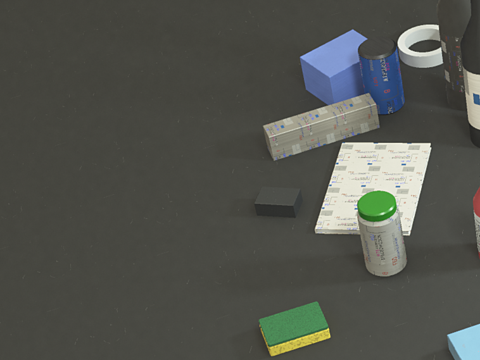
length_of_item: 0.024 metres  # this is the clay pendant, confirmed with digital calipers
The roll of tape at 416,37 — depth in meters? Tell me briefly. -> That's 2.77 metres.
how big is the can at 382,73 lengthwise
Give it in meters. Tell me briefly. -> Looks like 0.13 metres.
